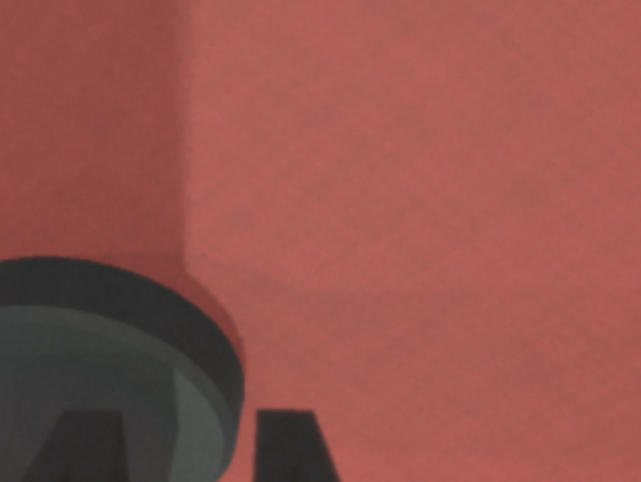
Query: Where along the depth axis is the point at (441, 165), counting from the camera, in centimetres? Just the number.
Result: 34.9
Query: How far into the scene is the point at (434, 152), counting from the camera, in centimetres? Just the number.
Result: 34.7
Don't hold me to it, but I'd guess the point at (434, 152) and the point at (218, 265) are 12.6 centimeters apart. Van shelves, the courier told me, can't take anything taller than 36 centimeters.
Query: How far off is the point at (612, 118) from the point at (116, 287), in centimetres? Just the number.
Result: 13
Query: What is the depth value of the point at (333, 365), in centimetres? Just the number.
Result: 40.4
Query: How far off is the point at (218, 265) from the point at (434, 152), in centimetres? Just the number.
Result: 6.7
